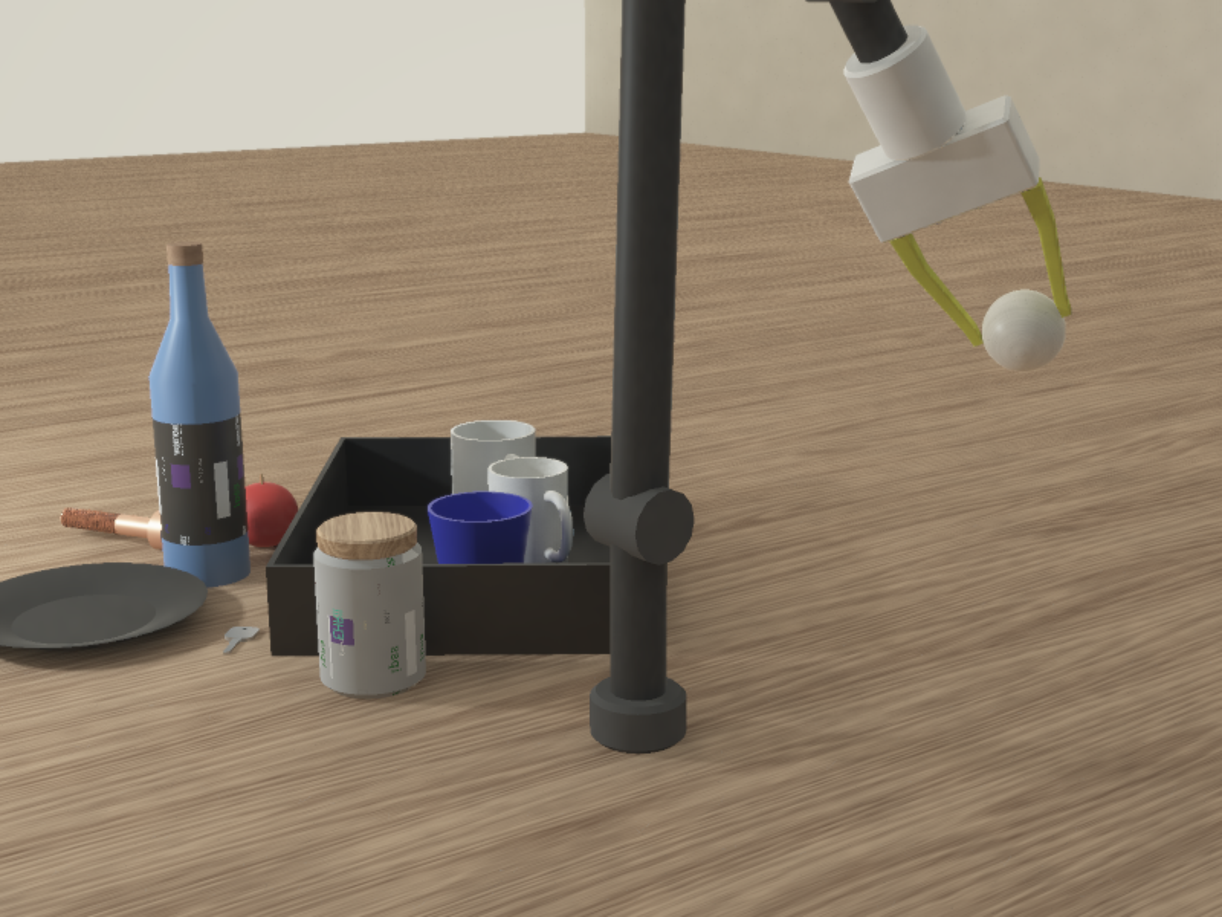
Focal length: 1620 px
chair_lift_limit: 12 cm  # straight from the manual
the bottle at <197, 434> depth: 141 cm
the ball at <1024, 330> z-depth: 129 cm
